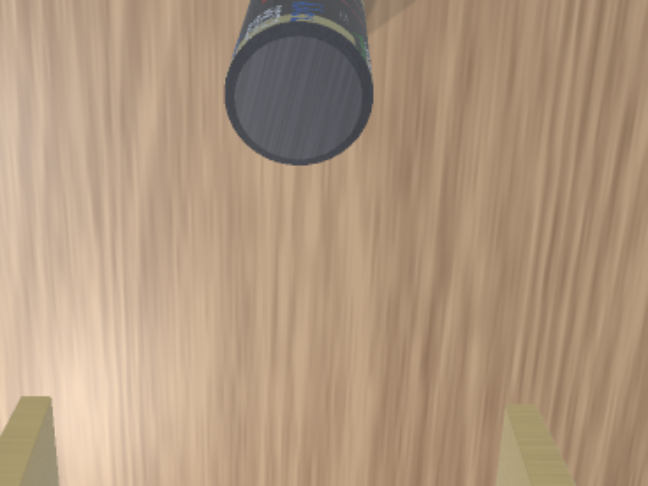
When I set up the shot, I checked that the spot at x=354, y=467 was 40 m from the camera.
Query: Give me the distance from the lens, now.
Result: About 0.6 m, going by the photo. Is 40 m a typo?
